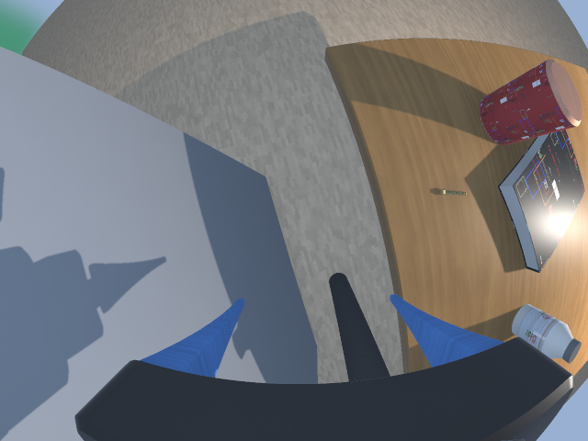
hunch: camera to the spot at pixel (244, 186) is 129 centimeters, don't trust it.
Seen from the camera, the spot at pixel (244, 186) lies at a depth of 65 centimeters.
